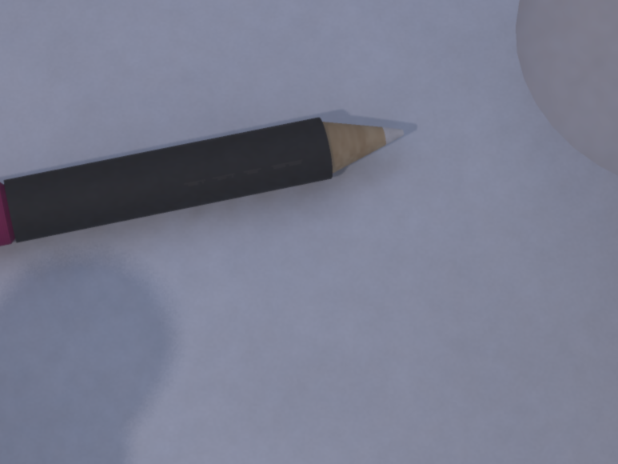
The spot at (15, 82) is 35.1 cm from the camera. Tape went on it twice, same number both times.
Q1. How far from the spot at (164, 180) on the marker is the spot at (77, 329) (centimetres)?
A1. About 2.9 cm.

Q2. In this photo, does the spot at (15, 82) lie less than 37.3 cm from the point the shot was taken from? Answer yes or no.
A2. Yes.

